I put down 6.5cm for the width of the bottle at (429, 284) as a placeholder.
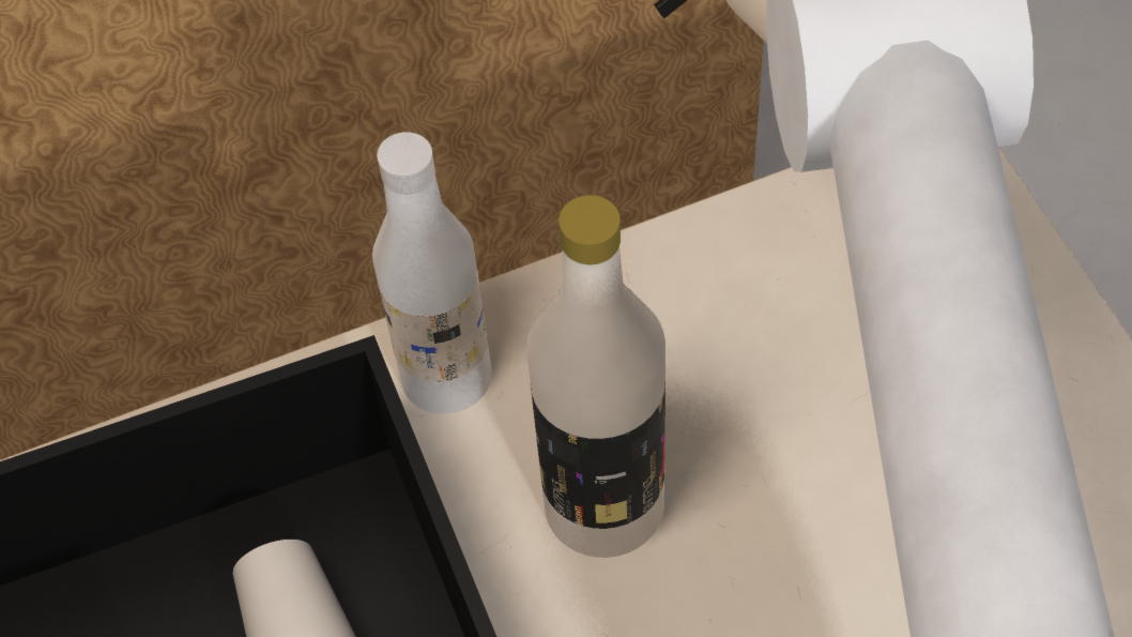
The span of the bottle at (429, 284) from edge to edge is 5.7cm.
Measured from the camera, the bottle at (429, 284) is 108.6cm away.
